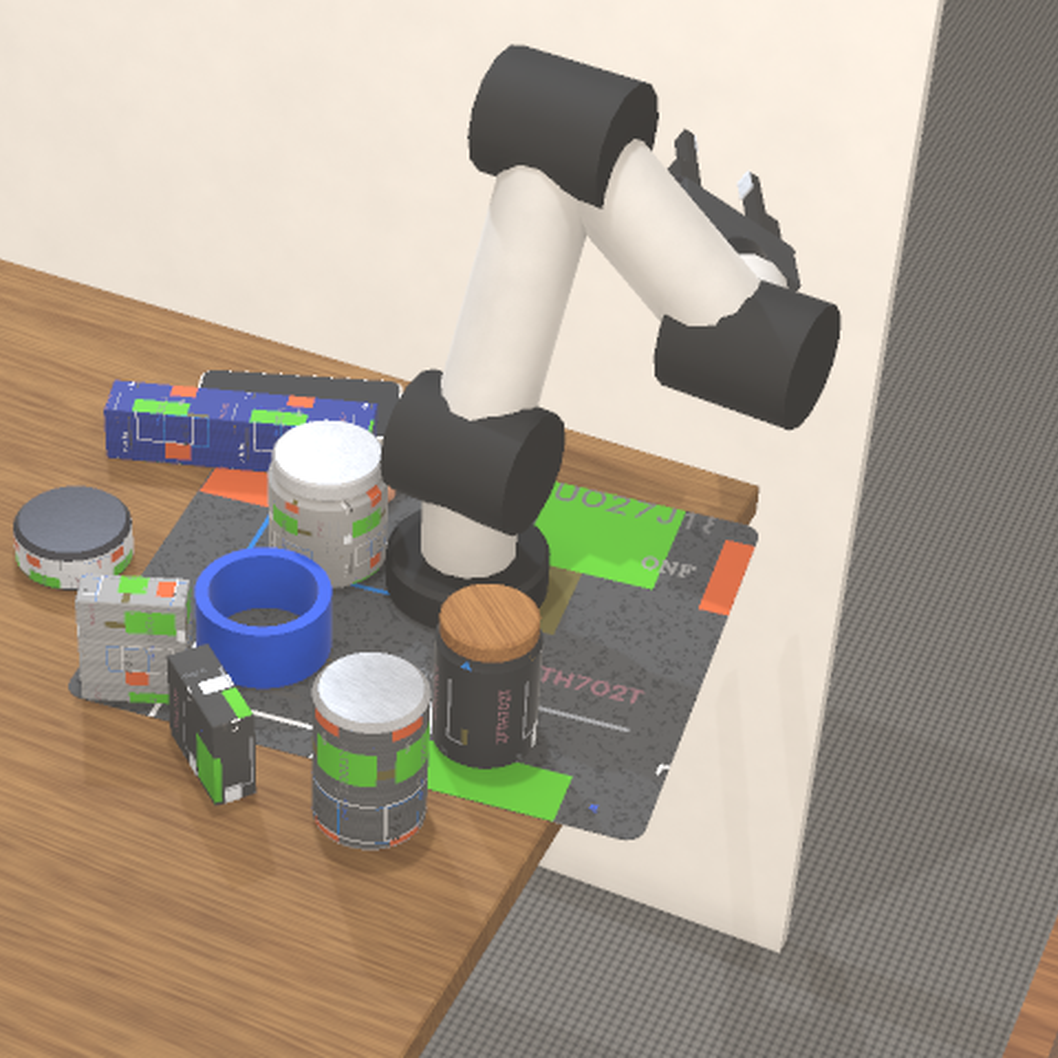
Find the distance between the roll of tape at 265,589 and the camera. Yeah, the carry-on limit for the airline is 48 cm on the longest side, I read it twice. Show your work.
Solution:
True span: about 9.0 cm
Edges: (197, 617), (329, 617)
Apparent span = 329 - 197 = 132 px
Focal length: about 2580 px
Depth = focal length * true span / apparent span = 2580 * 9.0 / 132 = 175.9 cm
